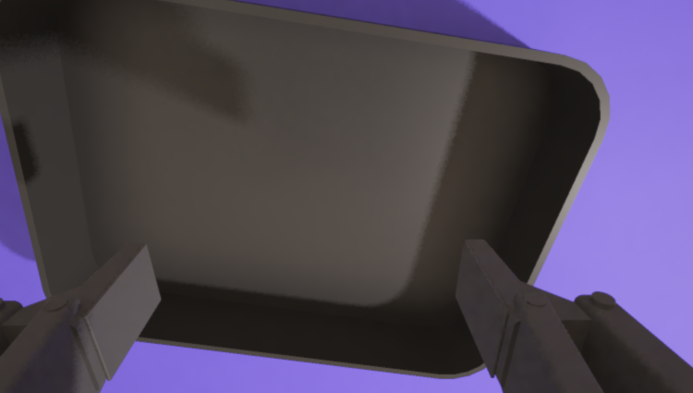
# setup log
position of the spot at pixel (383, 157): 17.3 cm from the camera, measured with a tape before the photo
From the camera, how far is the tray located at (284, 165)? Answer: Around 17.4 cm
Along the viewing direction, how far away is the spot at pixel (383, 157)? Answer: 17.3 cm
